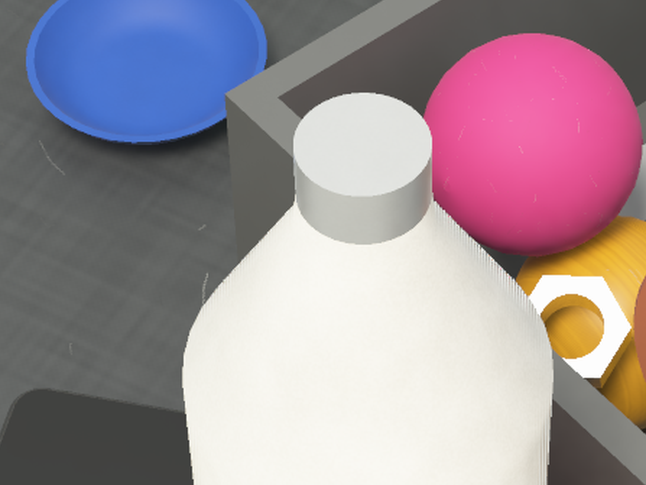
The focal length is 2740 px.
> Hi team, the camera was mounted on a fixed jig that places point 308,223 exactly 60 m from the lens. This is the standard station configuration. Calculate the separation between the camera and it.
That 60 m doesn't fit this picture. I'd estimate 59.7 centimetres.
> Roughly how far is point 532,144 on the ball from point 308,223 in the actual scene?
25.1 centimetres
